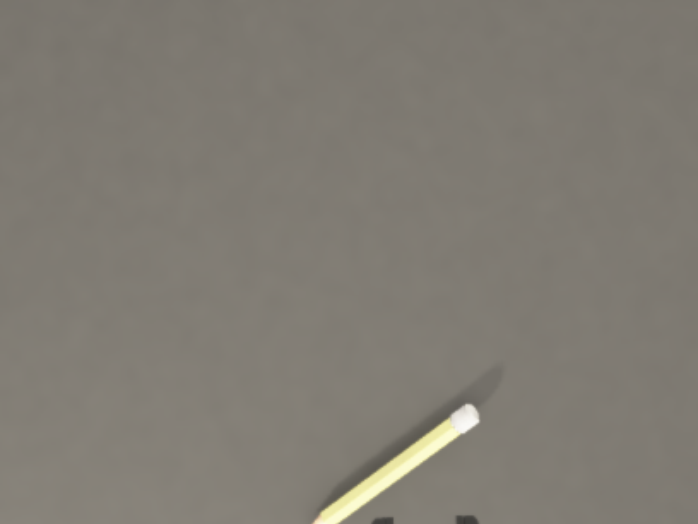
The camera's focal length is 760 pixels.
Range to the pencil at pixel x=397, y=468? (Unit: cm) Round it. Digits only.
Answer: 35
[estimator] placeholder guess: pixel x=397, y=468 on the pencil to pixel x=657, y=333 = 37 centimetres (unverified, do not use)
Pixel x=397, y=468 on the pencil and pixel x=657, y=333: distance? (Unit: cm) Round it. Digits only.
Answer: 13
